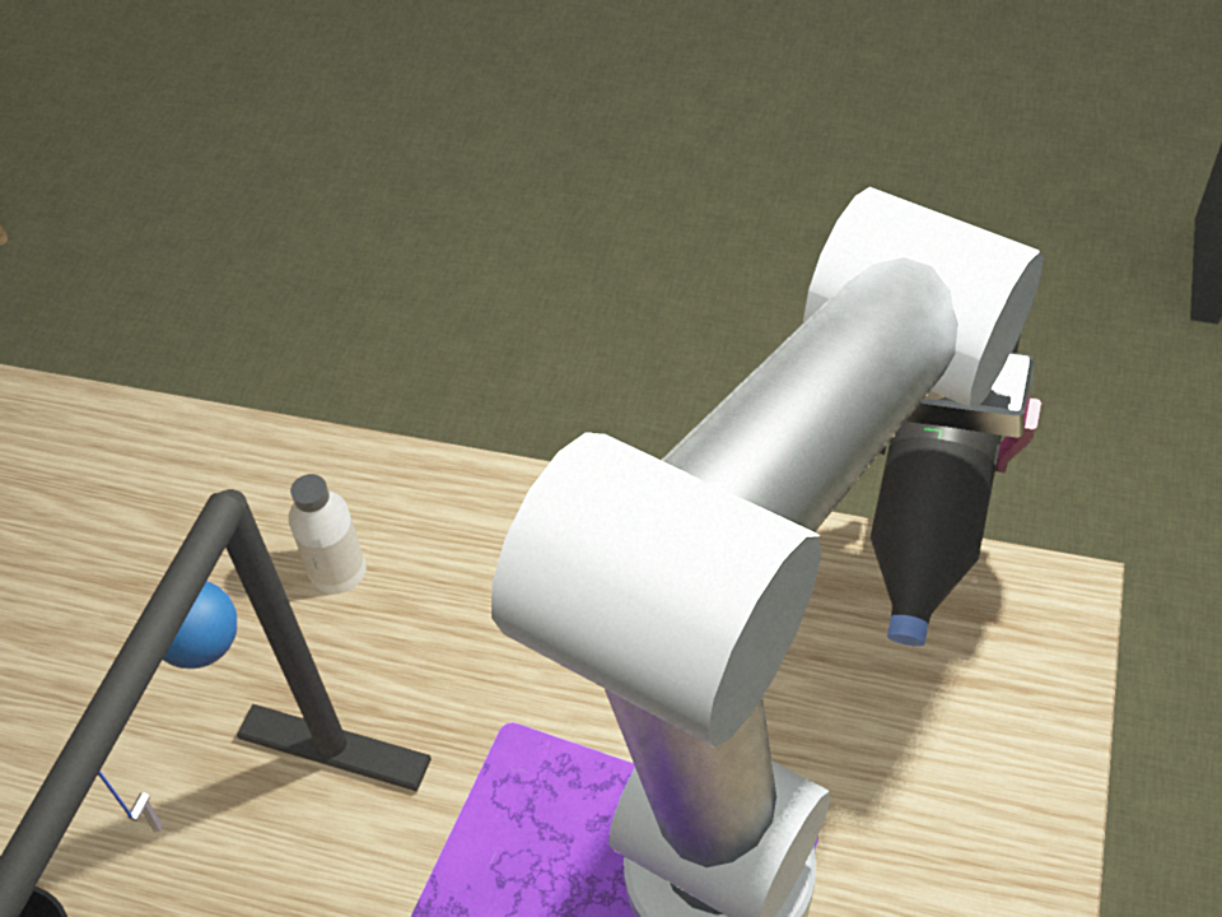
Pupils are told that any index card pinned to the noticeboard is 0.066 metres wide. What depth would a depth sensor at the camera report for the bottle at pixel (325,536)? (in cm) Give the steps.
Real size ~ 4.8 cm
Opposite edges: (296, 542), (352, 524)
Size in the image = sqrt((352 - 296)**2 + (542 - 524)**2) = 59 px
Focal length ~ 1540 px
Distance from the camera = focal length * real size / size in the image = 1540 * 4.8 / 59 = 125.3 cm
